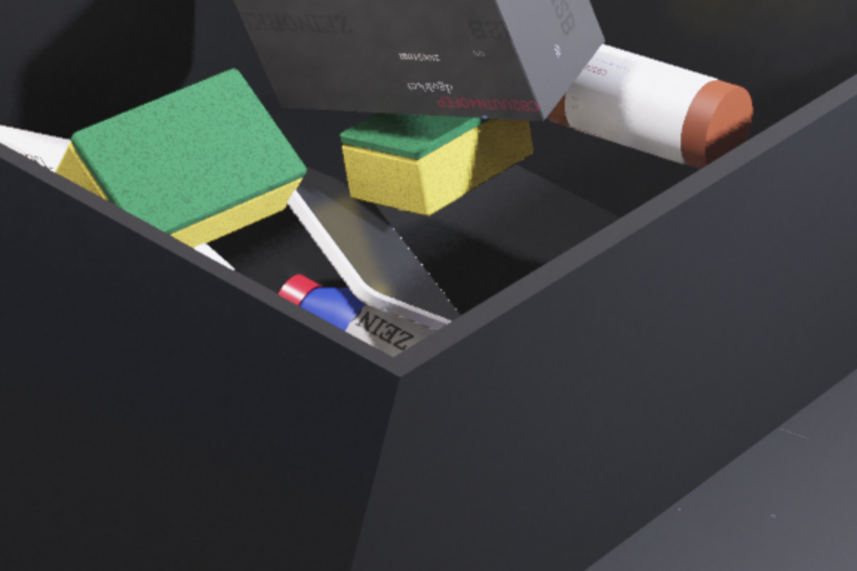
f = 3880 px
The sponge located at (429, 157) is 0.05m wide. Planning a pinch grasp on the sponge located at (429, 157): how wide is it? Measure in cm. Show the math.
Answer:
Actual size = 5.0 cm, as given
There's nothing to calculate: the width is 5.0 cm.
